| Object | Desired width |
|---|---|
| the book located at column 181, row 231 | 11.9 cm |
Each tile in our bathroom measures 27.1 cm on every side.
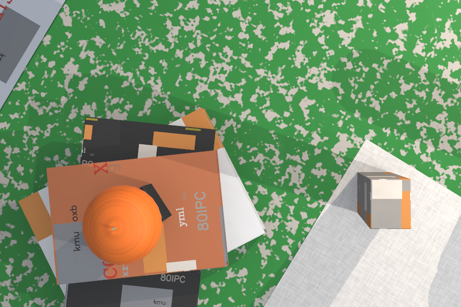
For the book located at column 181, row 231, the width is 11.8 cm.
